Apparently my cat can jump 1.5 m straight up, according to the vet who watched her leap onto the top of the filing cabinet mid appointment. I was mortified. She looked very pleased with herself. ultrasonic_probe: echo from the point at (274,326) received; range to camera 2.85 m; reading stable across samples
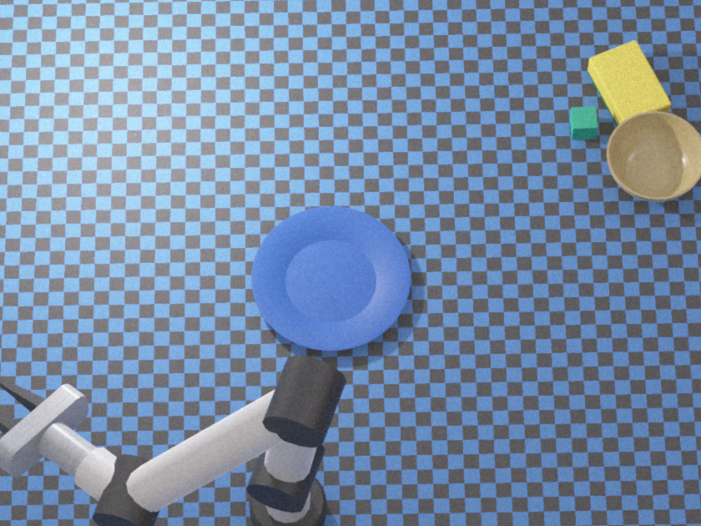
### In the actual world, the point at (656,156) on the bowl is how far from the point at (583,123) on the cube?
0.08 m

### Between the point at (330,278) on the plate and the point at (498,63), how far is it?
0.3 m

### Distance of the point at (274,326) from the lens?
2.85 m

